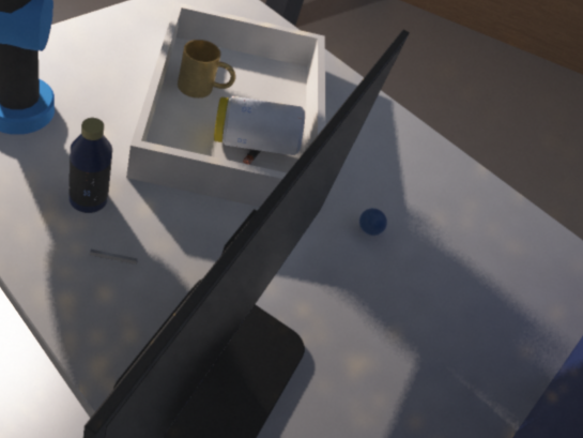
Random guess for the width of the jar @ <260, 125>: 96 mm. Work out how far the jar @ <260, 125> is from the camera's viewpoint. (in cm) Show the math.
True span ≈ 8.0 cm
Edges: (256, 149), (263, 101)
Span in pixels = √((263 - 256)² + (149 - 101)²) = 49 px
Focal length ≈ 610 px
Depth = focal length · true span / span in pixels = 610 · 8.0 / 49 = 99.6 cm
